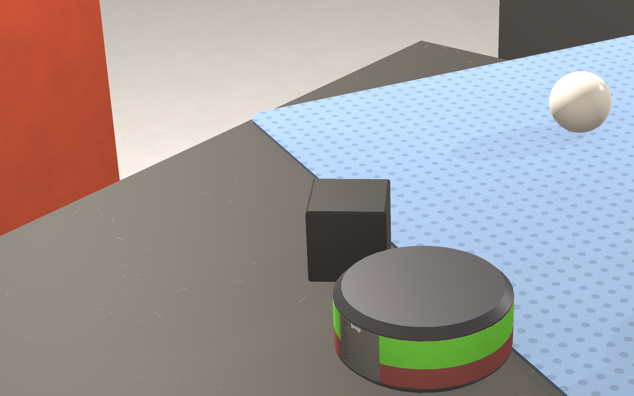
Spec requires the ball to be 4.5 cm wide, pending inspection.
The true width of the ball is 3.9 cm.
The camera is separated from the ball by 83.6 cm.
